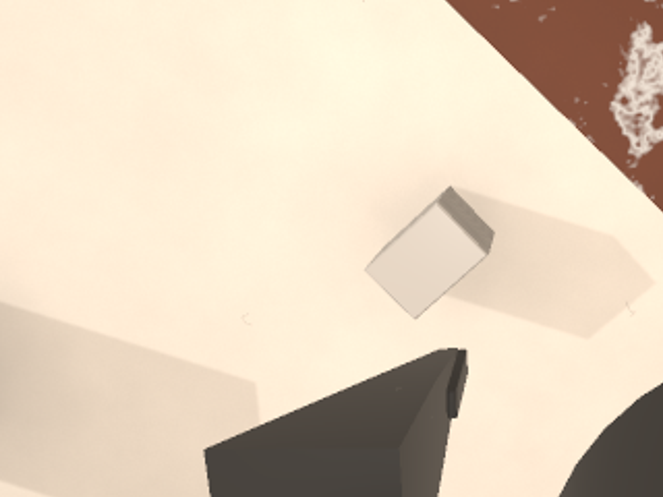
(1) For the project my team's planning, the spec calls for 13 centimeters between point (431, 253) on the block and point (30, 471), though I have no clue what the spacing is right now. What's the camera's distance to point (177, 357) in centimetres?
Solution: 25.2
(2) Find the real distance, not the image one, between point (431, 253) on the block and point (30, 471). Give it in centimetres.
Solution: 17.5
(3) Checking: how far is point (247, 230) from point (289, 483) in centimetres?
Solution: 13.8
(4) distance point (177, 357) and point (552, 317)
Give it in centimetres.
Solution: 12.7
